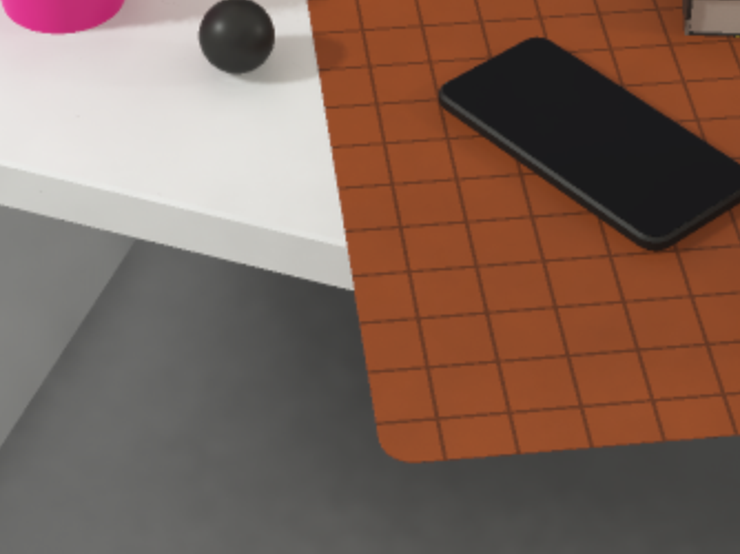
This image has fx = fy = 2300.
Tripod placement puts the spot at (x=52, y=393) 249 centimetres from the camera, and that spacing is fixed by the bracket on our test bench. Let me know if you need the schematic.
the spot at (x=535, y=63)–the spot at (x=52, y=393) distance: 134 centimetres
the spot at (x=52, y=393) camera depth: 249 centimetres
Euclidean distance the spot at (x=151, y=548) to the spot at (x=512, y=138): 122 centimetres
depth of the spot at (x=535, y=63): 124 centimetres
